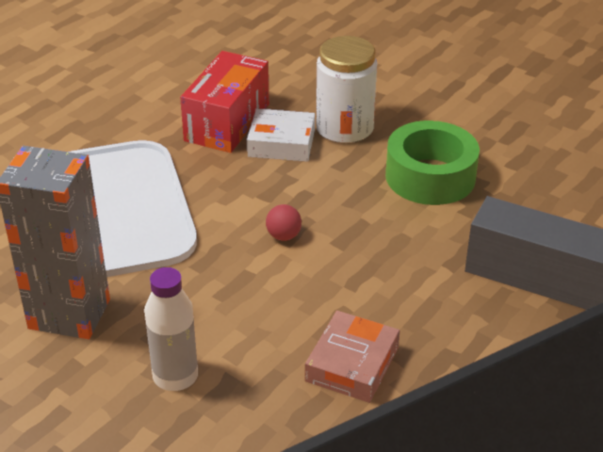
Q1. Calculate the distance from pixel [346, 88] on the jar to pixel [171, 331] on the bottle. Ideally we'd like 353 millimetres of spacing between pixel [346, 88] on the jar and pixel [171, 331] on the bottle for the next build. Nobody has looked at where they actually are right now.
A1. Roughly 466 millimetres in a straight line.

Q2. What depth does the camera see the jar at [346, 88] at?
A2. It's roughly 1400 millimetres from the lens.

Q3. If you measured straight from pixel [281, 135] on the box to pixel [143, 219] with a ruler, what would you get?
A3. The distance is about 219 millimetres.

